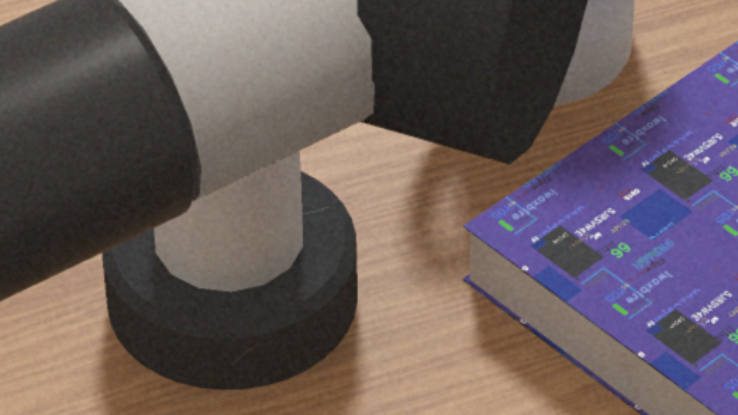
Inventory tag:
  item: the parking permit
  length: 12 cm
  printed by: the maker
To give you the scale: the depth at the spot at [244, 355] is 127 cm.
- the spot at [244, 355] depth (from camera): 127 cm.
